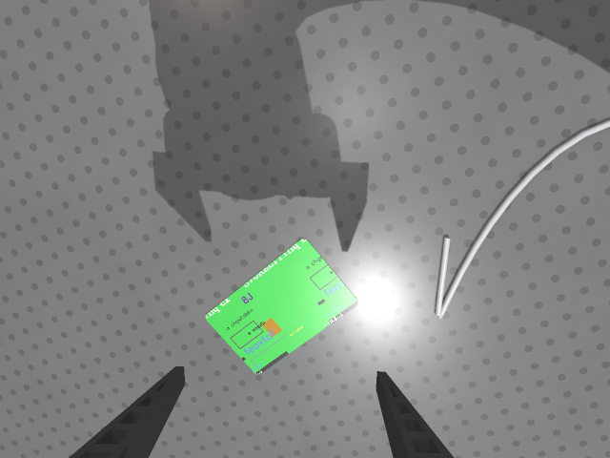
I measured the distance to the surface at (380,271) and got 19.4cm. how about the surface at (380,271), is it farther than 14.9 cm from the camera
yes
